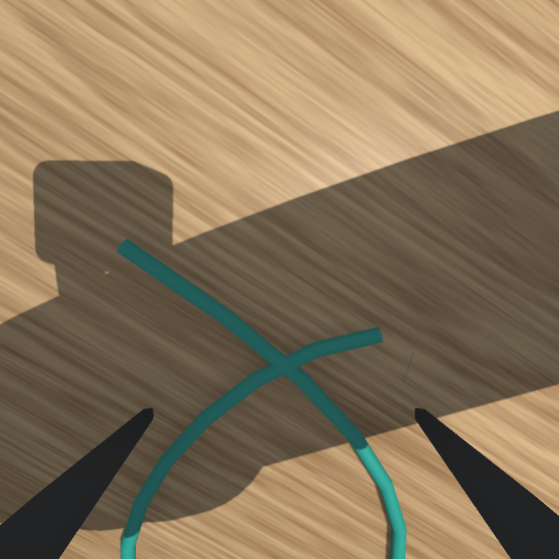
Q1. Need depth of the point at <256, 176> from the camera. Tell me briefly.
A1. Roughly 0.126 meters.

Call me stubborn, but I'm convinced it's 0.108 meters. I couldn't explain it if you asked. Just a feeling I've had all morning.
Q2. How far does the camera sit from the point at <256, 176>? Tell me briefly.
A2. 0.126 meters from the camera.

